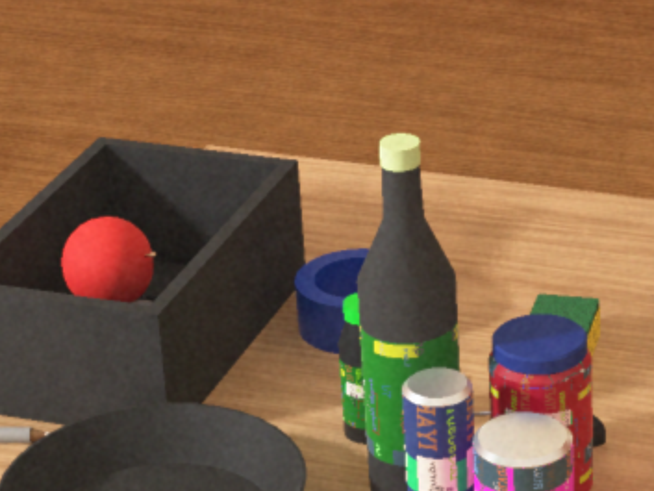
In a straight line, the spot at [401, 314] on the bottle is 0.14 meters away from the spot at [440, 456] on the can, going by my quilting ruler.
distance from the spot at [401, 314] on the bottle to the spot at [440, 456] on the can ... 0.14 meters
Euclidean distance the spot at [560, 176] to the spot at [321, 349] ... 2.59 meters
